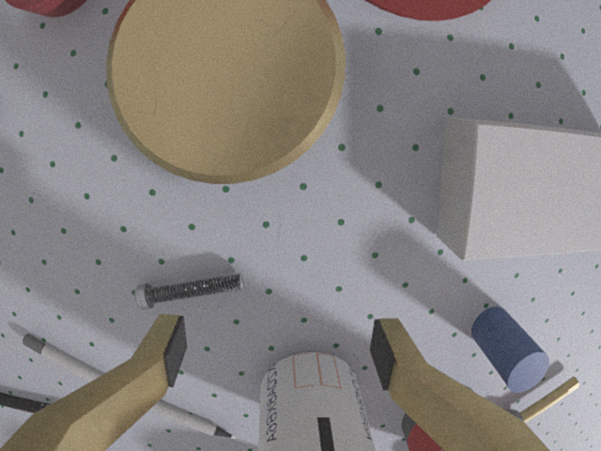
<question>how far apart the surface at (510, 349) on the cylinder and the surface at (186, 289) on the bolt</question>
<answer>15.8 cm</answer>
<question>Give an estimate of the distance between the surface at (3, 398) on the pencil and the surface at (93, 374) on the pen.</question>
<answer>9.1 cm</answer>
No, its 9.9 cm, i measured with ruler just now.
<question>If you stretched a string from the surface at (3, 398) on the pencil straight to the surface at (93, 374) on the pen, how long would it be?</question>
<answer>9.9 cm</answer>
